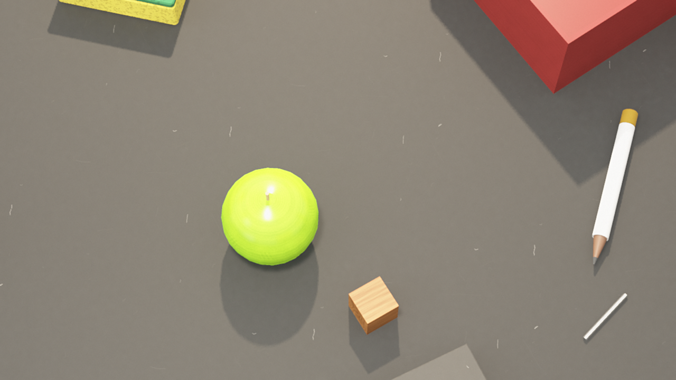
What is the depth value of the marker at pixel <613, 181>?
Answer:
about 105.8 cm
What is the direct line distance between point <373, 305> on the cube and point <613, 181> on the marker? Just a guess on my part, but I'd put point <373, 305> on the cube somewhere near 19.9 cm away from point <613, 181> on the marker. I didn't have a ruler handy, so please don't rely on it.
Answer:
about 20.8 cm
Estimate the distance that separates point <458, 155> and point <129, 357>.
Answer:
about 28.9 cm
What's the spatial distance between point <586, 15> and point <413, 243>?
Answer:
about 23.9 cm
